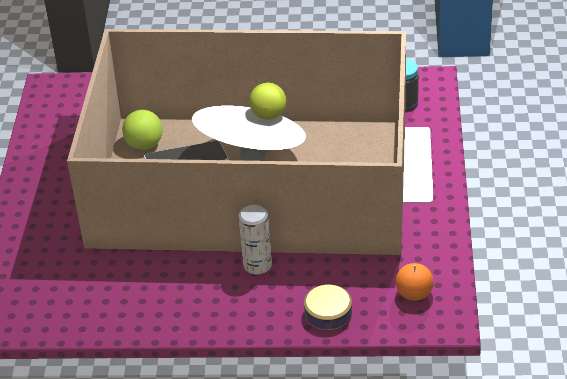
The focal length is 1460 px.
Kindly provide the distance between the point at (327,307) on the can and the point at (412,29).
Approximately 1.89 m
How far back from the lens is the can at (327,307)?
Approximately 2.58 m
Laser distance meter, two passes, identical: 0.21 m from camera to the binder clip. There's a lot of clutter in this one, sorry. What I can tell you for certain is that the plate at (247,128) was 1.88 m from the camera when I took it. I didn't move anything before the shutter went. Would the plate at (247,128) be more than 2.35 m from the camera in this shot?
No
